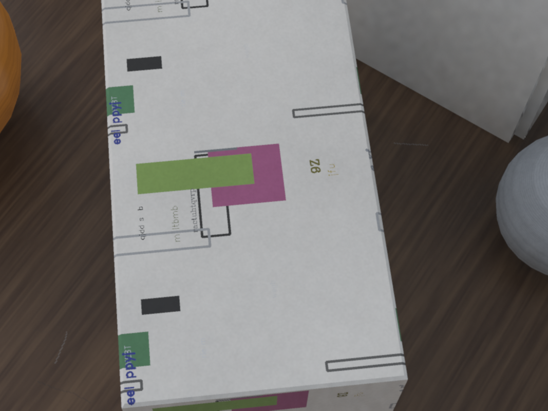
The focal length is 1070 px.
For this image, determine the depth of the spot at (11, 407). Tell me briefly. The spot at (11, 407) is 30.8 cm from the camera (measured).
30.8 cm.
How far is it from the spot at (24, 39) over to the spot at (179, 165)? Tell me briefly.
12.3 cm
